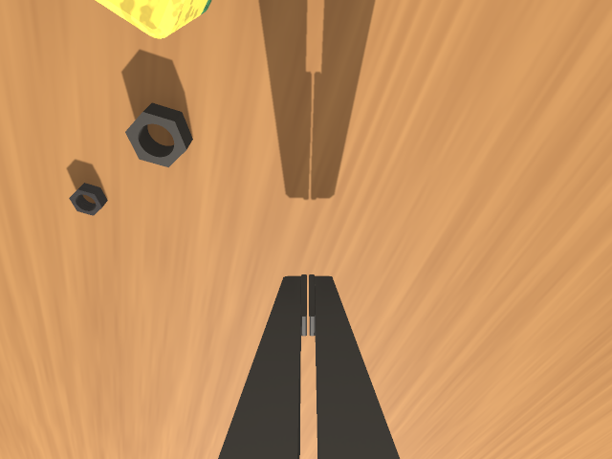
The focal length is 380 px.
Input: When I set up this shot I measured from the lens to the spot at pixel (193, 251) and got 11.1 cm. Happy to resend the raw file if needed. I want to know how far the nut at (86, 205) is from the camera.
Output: 10 cm
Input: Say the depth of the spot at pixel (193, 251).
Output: 11.1 cm
